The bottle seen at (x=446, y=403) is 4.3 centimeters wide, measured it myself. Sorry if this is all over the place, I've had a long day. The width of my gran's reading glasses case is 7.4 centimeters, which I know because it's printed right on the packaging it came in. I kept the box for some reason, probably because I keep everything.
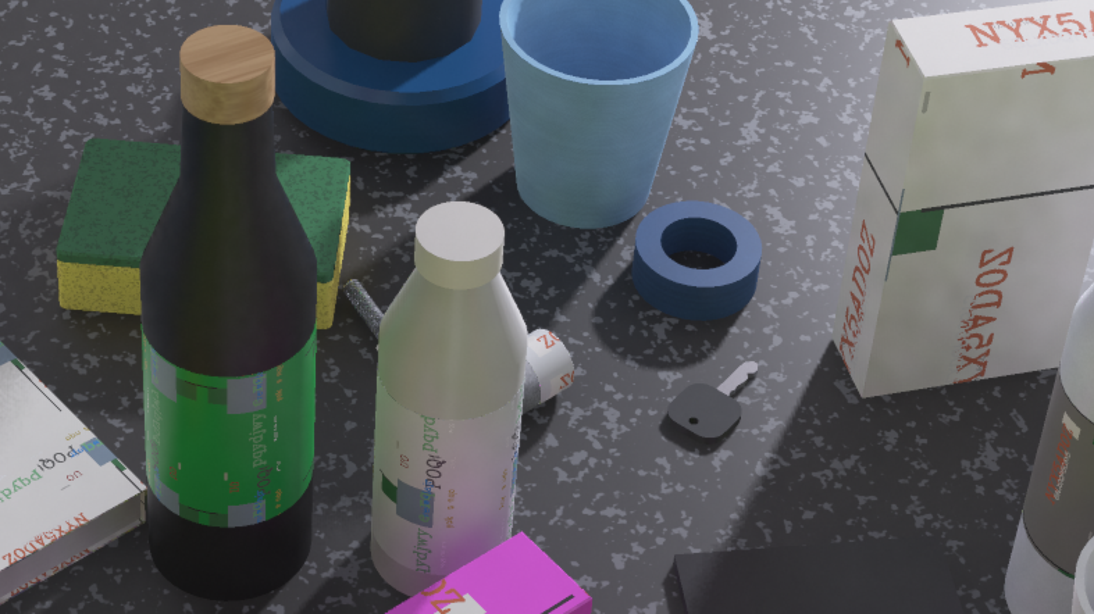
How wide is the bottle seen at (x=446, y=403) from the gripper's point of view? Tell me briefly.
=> 4.3 centimeters wide.
